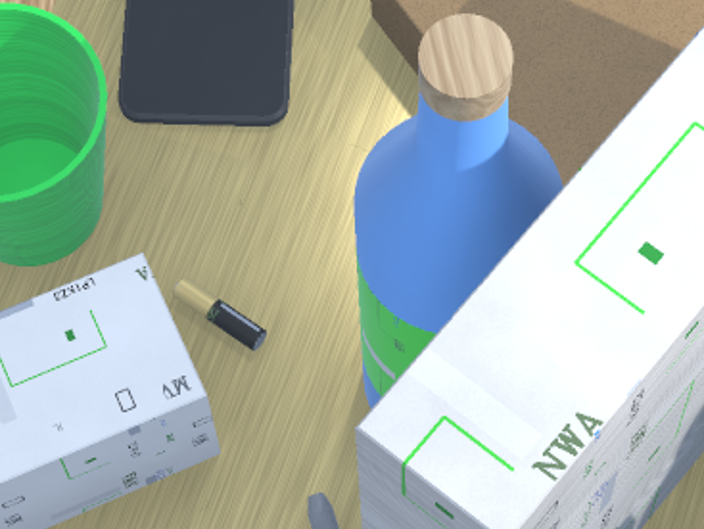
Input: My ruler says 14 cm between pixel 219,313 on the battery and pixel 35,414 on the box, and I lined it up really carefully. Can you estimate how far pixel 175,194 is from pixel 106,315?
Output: around 14.2 cm
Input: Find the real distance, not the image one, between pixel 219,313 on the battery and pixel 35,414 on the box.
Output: 14 cm
